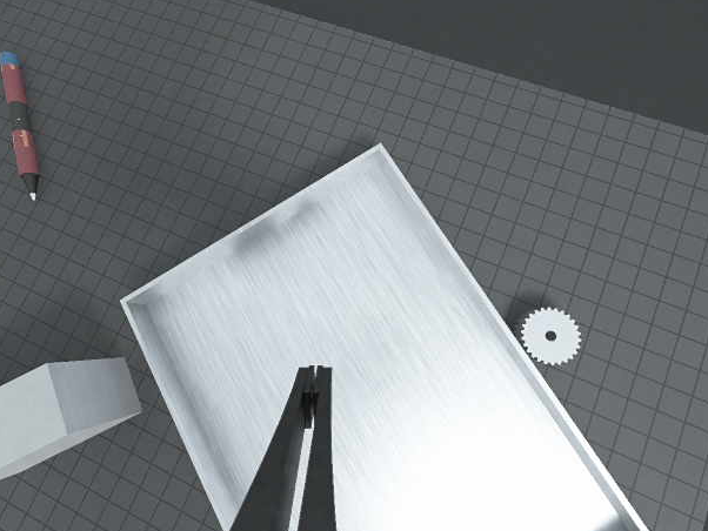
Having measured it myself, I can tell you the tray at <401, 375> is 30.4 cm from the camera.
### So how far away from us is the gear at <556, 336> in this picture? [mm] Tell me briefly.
The gear at <556, 336> sits 287 mm from the camera.

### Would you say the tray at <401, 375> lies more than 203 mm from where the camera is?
Yes.

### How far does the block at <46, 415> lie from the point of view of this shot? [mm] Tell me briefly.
The distance between the lens and the block at <46, 415> is 245 mm.

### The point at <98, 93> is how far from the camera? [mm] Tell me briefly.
The range from the camera to the point at <98, 93> is 383 mm.

